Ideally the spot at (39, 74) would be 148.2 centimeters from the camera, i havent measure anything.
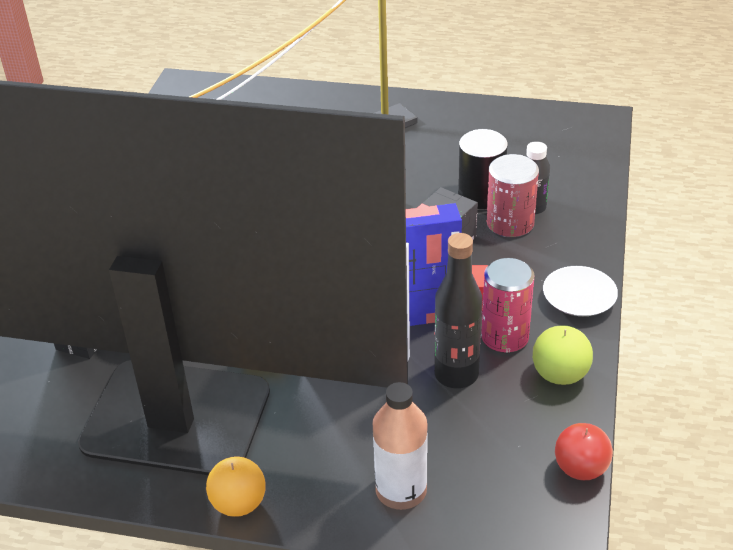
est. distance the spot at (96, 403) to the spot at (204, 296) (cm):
29.6
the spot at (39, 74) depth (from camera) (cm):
373.1
